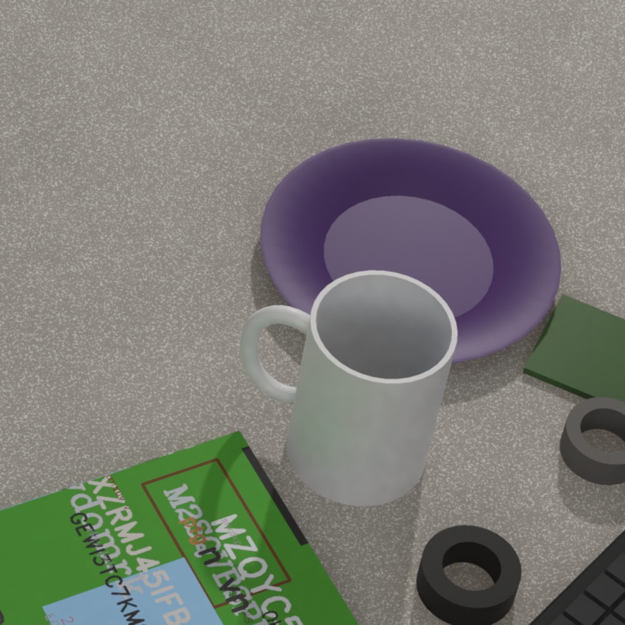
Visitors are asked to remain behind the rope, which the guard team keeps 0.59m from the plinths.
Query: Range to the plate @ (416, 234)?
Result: about 1.62m
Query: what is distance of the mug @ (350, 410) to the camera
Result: about 1.42m
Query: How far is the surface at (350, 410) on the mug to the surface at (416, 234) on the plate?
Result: about 0.22m
